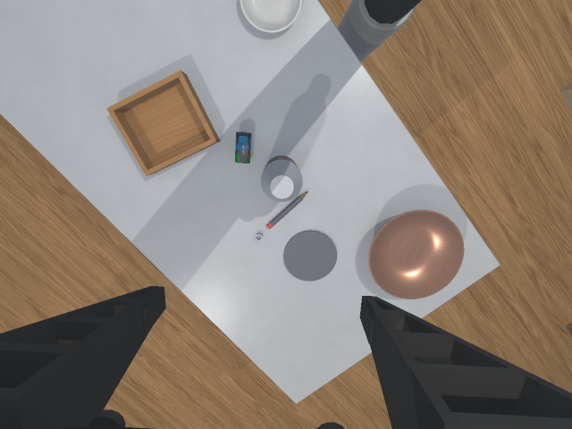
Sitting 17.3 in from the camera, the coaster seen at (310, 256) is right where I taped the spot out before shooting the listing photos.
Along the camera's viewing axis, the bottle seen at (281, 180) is 11.6 in out.
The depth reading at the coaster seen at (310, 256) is 17.3 in.
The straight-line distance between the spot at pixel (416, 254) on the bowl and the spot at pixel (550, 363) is 49.9 in.
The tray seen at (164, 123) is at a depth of 15.4 in.
